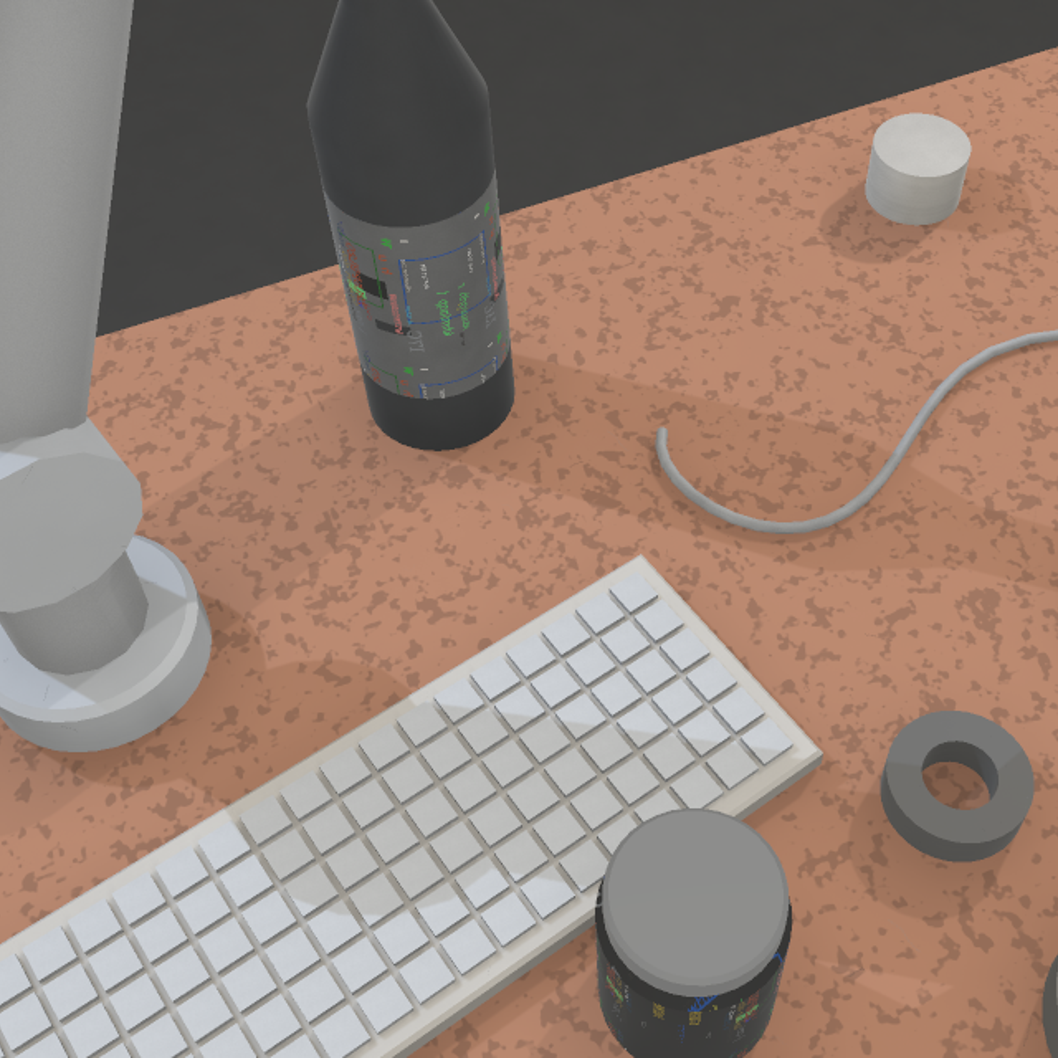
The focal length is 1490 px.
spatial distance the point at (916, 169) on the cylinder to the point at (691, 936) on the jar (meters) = 0.487
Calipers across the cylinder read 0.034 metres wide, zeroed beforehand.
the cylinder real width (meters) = 0.034
